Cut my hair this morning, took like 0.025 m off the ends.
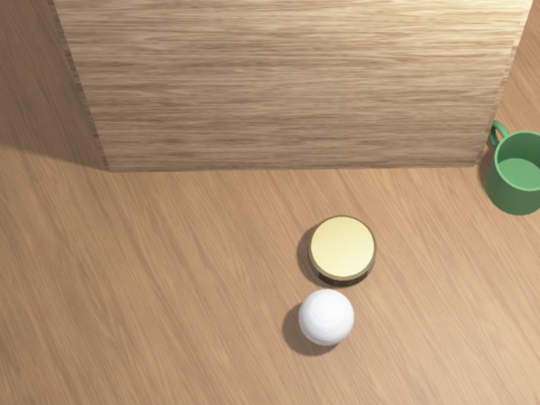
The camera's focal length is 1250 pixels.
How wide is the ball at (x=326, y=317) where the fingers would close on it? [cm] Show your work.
Distance ≈ 148.0 cm
Opposite edges: (306, 298), (345, 337)
Apparent size = sqrt((345 - 306)^2 + (337 - 298)^2) = 55 px
True size = distance * apparent size / focal length = 148.0 * 55 / 1250 = 6.5 cm
